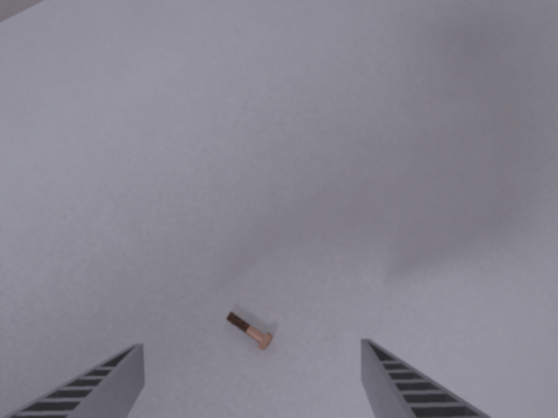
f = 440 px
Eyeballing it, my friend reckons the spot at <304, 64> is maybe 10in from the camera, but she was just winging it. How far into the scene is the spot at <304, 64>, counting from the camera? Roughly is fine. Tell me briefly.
Close to 13in.

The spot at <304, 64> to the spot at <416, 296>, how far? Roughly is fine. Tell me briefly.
That's roughly 7in.

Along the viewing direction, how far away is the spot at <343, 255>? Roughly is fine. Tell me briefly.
Its depth is about 10in.

